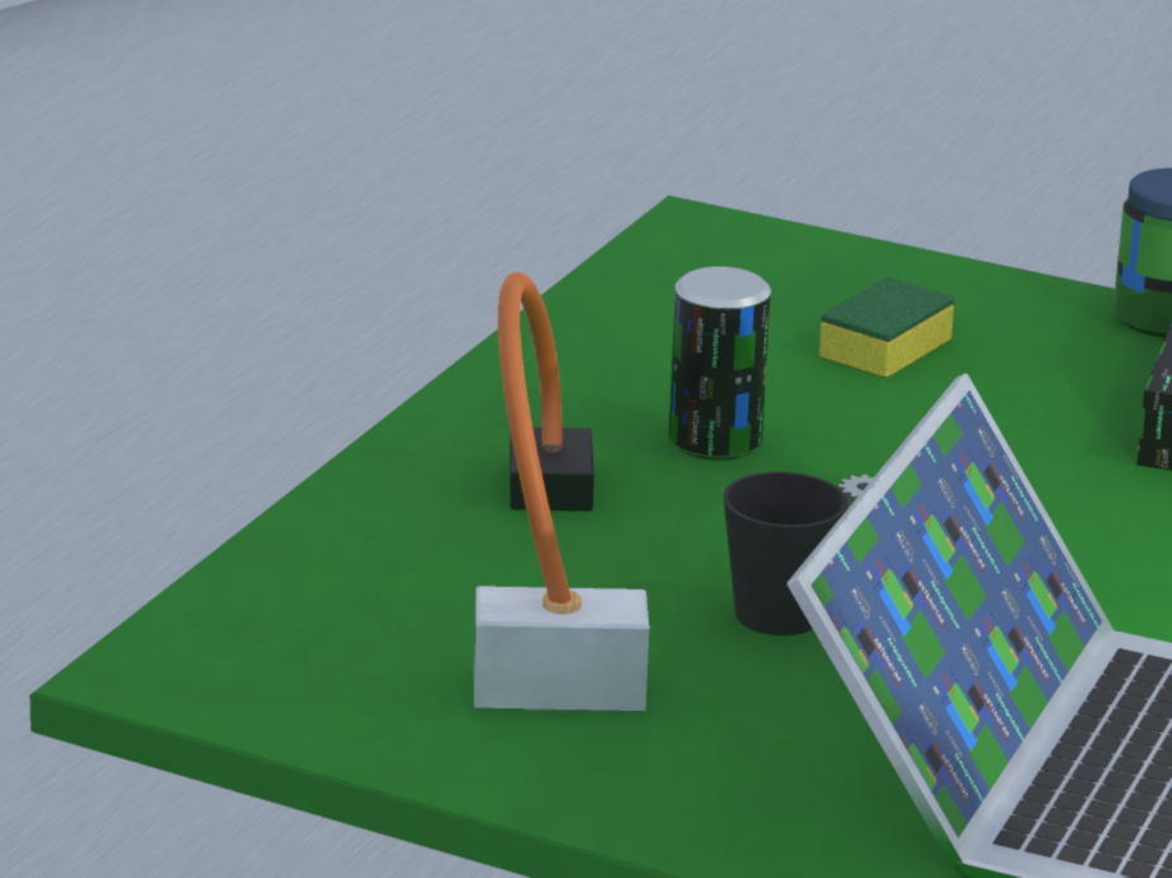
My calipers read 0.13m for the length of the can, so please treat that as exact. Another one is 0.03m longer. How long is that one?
That comes to 0.16m.
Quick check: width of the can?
0.06m wide.
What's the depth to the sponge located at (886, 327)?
2.91m from the camera.
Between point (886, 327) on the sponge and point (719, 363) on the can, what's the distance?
Straight line: 0.2m.
